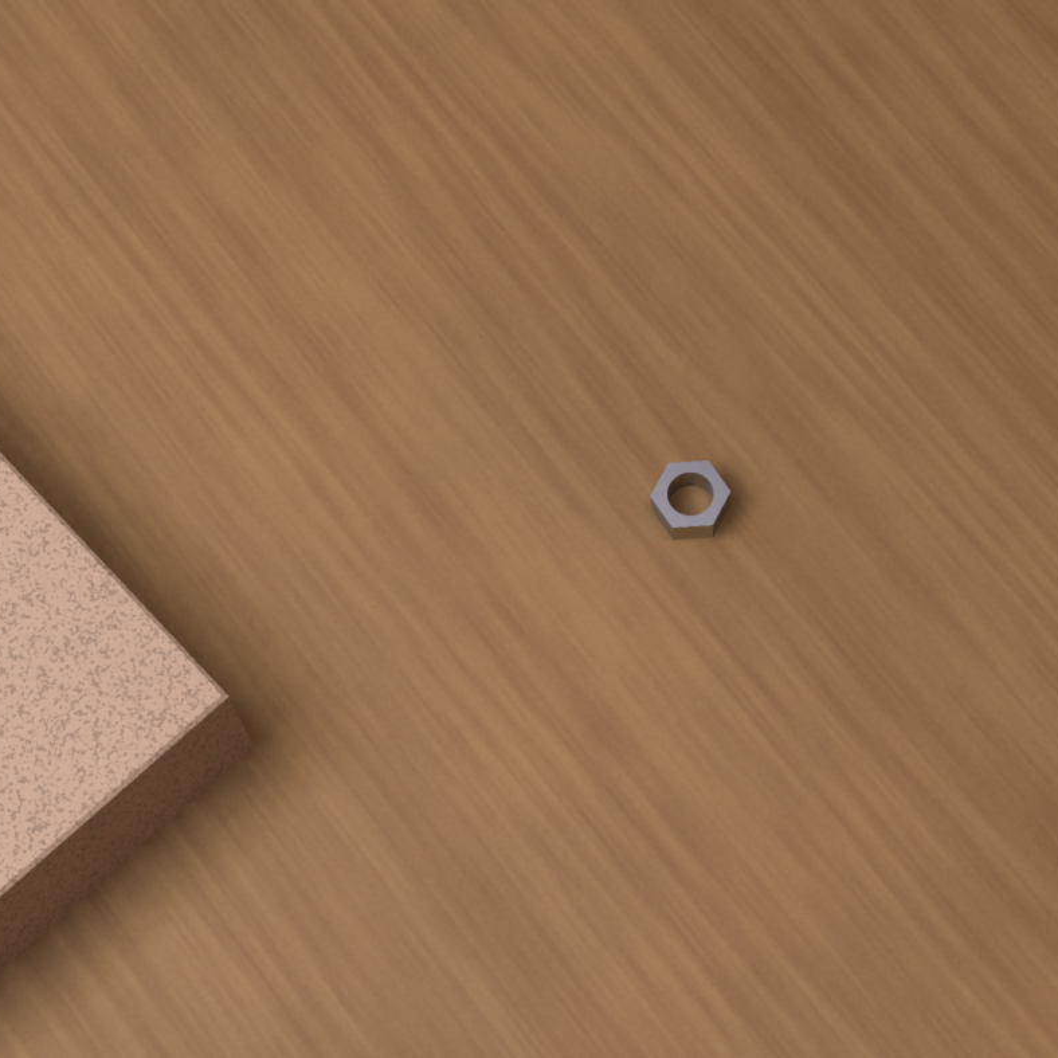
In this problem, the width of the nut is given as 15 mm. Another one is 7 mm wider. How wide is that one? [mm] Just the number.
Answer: 22
